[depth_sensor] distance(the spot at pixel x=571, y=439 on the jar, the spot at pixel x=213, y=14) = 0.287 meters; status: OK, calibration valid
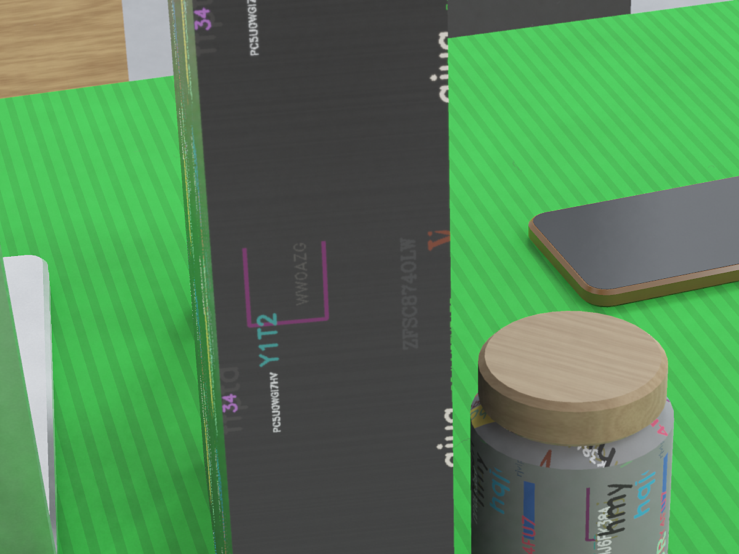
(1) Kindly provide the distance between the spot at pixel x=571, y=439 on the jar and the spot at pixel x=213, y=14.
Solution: 0.287 meters.
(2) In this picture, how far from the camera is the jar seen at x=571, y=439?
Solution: About 0.868 meters.
